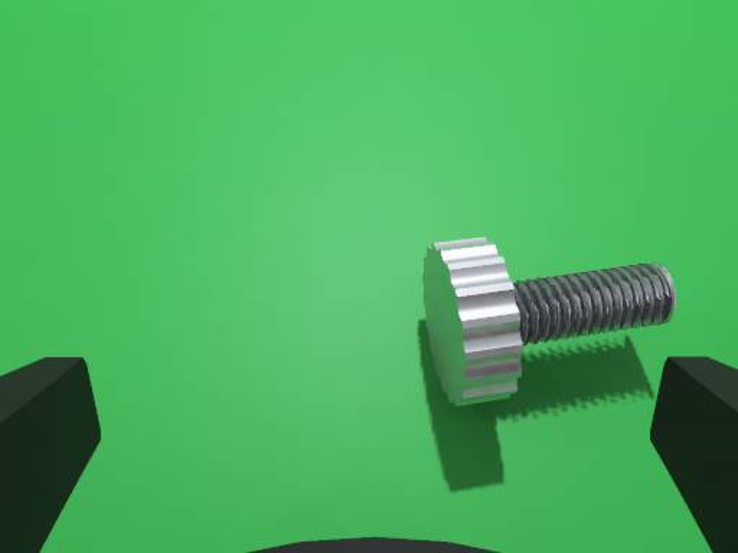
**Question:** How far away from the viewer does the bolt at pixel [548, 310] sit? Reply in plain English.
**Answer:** Its depth is about 13.4 centimeters.

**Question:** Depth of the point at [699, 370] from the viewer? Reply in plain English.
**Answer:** I'd estimate 9.7 centimeters.

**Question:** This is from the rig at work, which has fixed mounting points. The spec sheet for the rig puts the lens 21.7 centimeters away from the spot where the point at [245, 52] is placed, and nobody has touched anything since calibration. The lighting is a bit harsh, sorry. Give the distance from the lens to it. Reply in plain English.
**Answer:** The stated value is 21.7 centimeters.

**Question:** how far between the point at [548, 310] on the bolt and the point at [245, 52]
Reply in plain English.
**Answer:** I get 15 centimeters.

